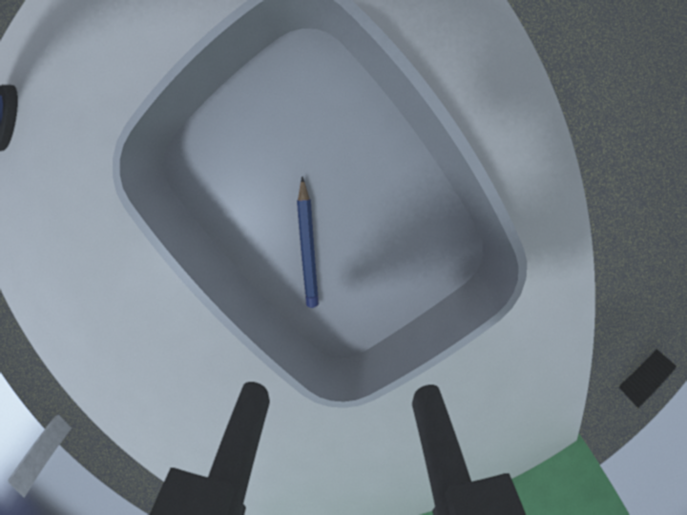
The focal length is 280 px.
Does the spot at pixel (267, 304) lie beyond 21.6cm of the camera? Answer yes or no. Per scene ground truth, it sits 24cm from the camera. yes
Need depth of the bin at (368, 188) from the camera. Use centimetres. 21.3cm
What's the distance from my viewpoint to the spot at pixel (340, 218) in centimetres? 22.1cm
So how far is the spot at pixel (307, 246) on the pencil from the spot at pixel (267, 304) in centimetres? 6.8cm
